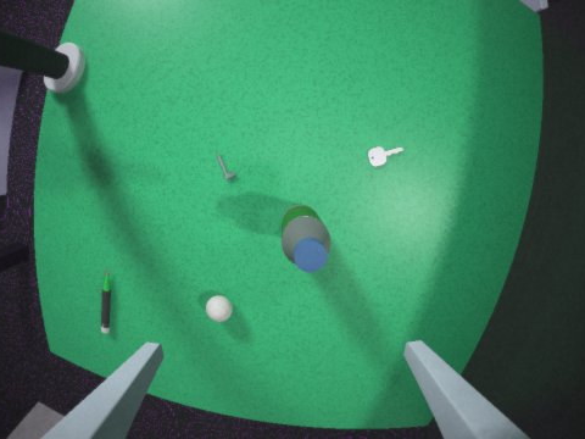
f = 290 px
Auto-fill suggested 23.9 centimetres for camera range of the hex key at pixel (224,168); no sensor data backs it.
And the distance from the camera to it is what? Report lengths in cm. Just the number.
38.2
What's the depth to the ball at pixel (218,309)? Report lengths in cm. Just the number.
38.8
